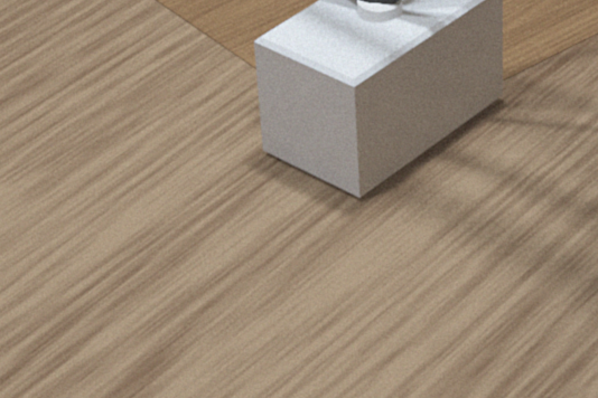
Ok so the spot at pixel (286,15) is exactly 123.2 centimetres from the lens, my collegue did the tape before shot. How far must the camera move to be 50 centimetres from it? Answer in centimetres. 73.2 centimetres
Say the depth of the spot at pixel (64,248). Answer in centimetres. 106.8 centimetres
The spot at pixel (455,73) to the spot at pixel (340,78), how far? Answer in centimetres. 8.5 centimetres
